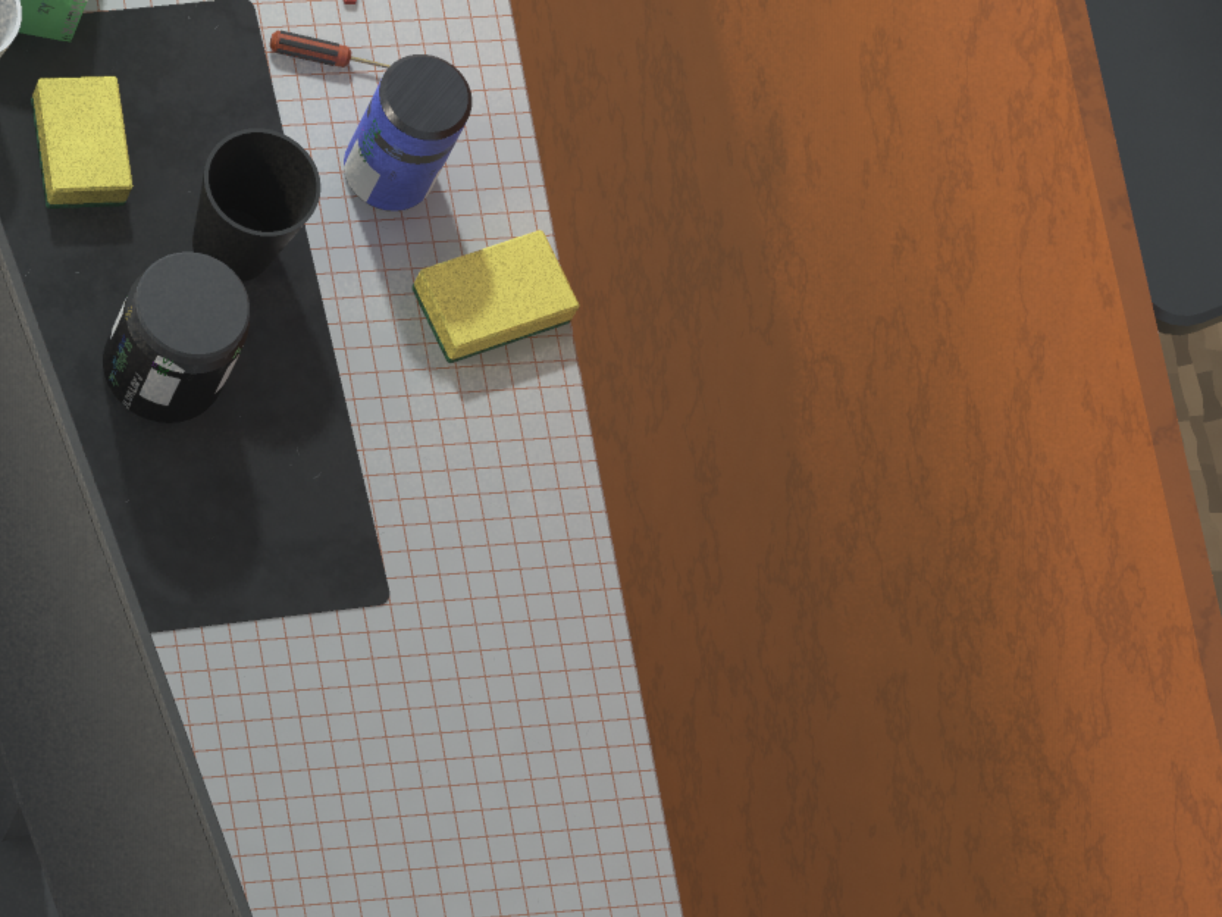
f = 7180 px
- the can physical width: 7 cm
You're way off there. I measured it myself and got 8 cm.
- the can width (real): 8 cm
